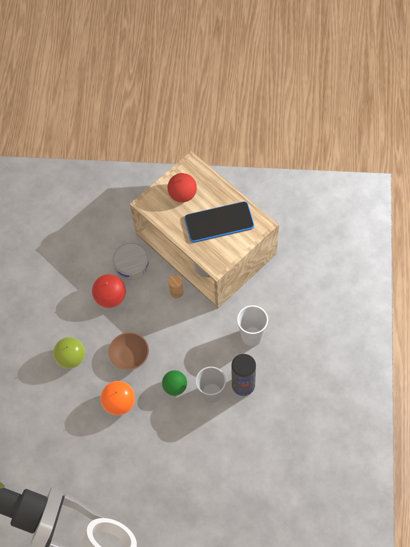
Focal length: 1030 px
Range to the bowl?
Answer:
2.39 m.
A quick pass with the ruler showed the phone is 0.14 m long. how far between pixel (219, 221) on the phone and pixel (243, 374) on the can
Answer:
0.34 m.
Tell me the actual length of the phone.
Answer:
0.14 m.
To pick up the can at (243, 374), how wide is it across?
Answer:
0.05 m.
